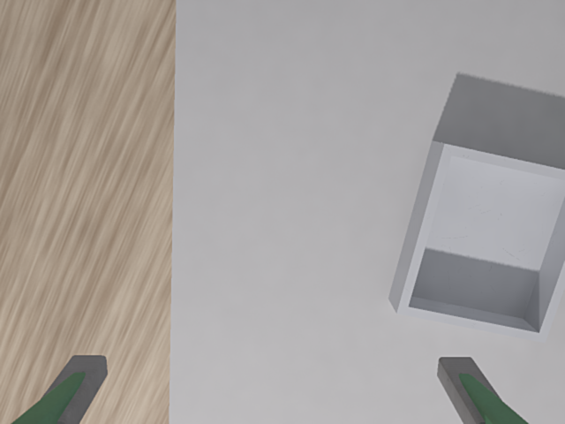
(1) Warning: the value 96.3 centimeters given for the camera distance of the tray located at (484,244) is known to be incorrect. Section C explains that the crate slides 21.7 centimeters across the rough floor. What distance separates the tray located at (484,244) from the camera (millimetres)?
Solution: 306
